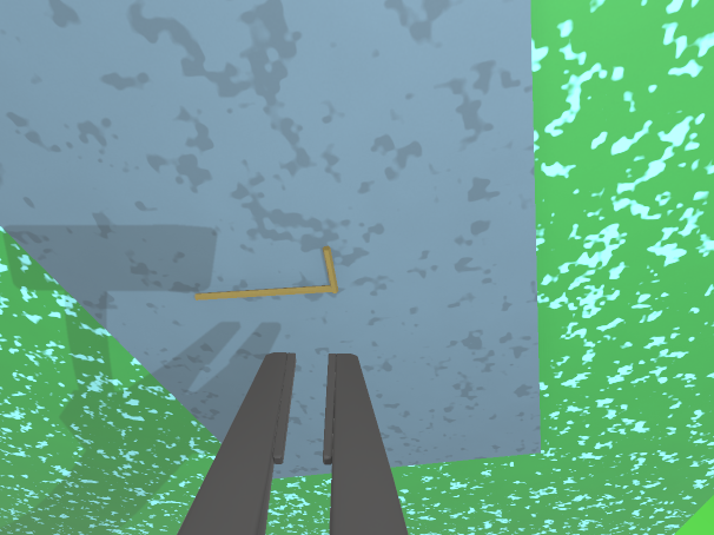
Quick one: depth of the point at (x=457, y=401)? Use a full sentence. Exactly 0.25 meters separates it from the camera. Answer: Measured from the camera, the point at (x=457, y=401) is 0.25 meters away.
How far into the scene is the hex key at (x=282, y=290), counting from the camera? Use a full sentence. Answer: The range from the camera to the hex key at (x=282, y=290) is 0.191 meters.
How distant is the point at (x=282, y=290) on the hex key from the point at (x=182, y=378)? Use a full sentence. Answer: The straight-line distance between the point at (x=282, y=290) on the hex key and the point at (x=182, y=378) is 0.102 meters.
